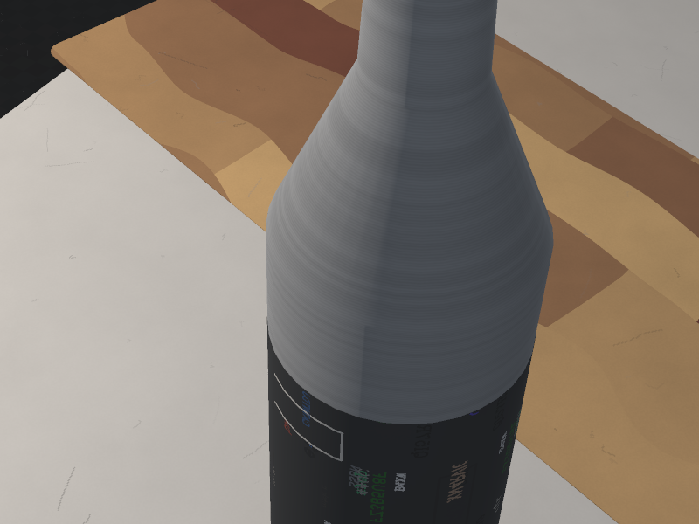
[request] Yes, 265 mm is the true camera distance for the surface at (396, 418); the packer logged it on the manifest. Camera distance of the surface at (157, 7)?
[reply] It's 575 mm away.
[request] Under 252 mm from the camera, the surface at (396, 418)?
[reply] No
